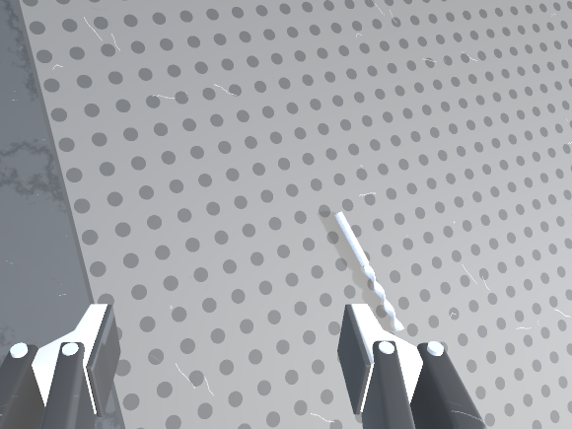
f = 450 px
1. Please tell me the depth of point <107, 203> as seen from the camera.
205 mm.
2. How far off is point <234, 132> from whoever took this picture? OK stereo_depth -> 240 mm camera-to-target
240 mm.
